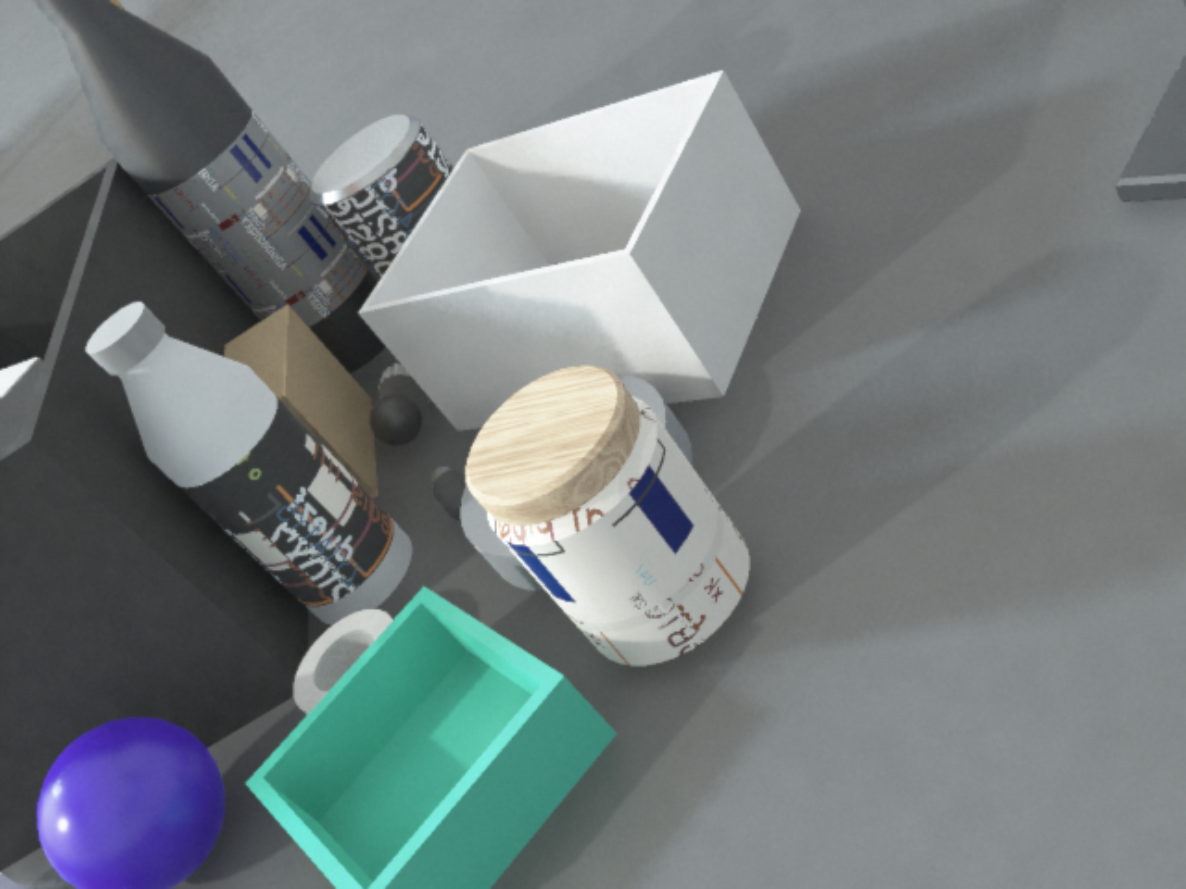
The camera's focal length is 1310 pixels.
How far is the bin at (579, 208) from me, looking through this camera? I'd say 0.705 m.
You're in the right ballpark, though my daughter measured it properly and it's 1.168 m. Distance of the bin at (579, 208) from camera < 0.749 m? No
